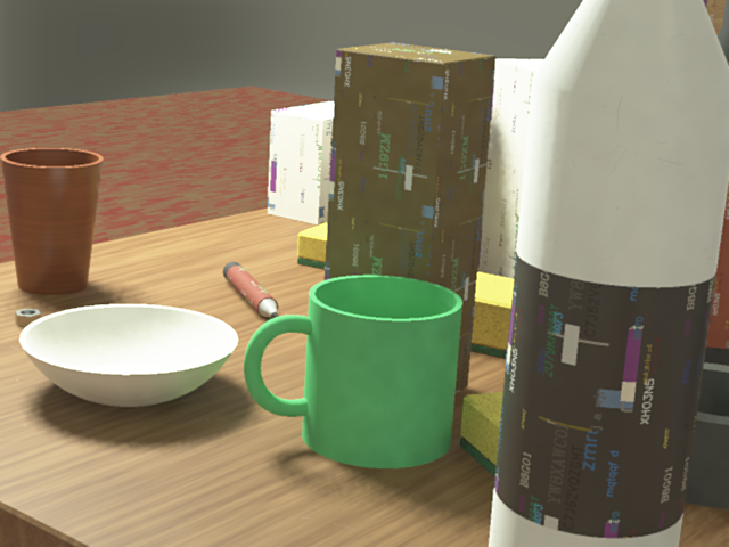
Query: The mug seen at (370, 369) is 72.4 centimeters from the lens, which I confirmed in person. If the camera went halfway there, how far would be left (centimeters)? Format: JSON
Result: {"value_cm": 36.2}
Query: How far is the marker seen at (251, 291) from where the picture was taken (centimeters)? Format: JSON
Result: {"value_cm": 100.2}
